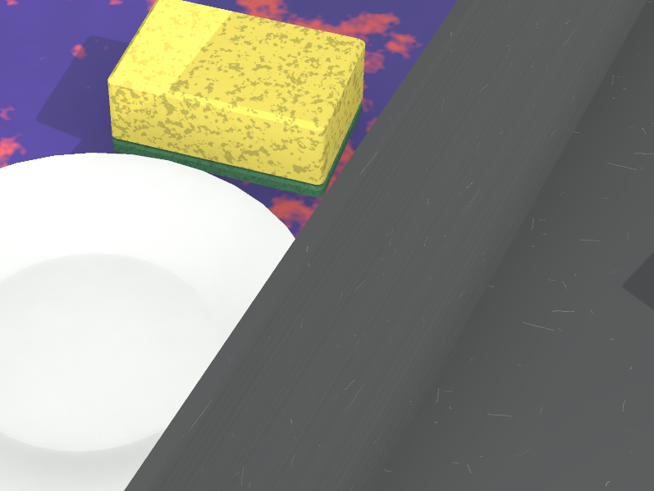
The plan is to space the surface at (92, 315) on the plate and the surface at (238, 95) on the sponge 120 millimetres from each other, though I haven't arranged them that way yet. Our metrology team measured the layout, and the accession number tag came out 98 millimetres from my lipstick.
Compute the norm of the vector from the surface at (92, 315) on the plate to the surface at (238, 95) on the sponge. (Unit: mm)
about 103 millimetres

